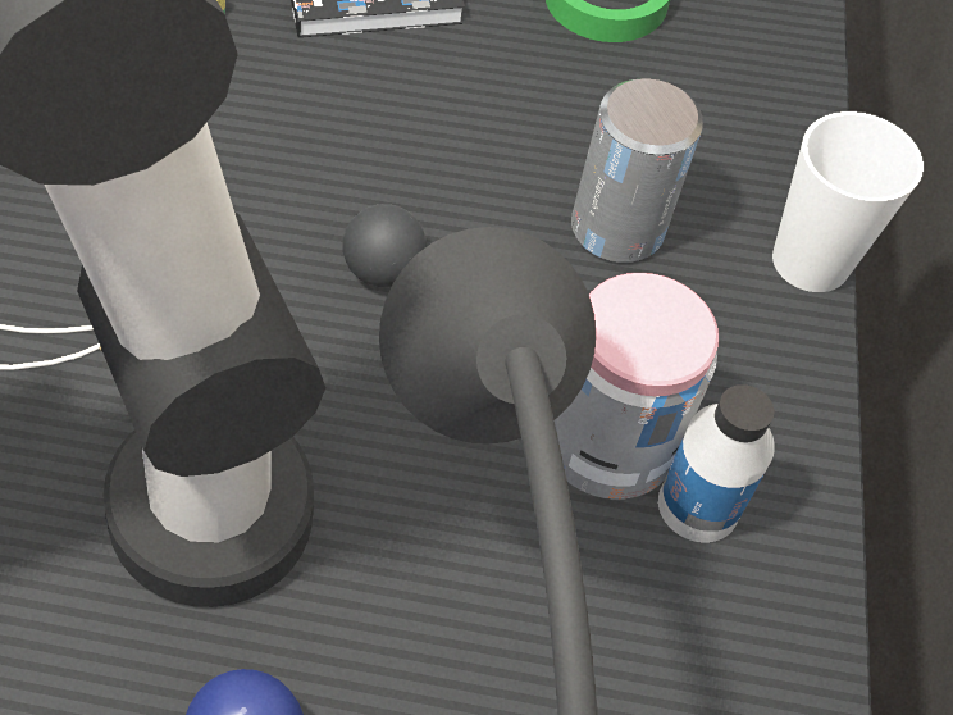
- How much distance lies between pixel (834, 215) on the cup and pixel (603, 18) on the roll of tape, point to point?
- about 276 millimetres
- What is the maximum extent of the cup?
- about 122 millimetres
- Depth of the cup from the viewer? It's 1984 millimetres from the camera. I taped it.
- 1984 millimetres
